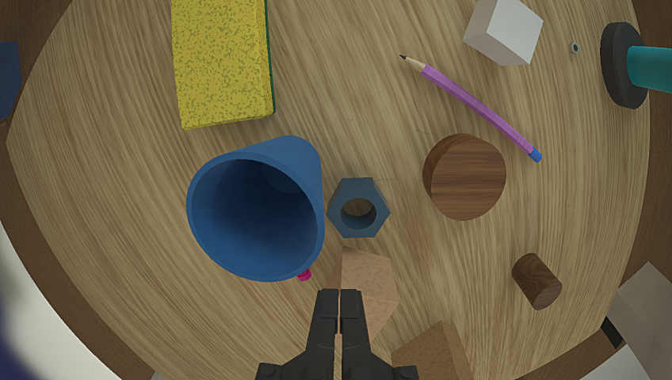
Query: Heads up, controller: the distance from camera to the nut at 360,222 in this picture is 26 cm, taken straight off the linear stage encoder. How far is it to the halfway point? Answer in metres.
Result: That comes to 0.13 m.
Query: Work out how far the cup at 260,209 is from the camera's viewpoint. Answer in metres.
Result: That's 0.224 m.
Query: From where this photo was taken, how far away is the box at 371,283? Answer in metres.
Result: The camera is 0.242 m from the box at 371,283.
